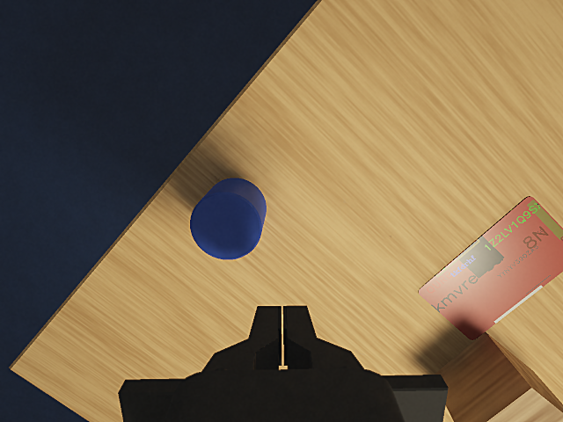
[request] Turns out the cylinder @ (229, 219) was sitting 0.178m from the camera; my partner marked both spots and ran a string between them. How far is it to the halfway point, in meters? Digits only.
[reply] 0.089
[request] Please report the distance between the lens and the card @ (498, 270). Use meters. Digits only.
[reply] 0.219
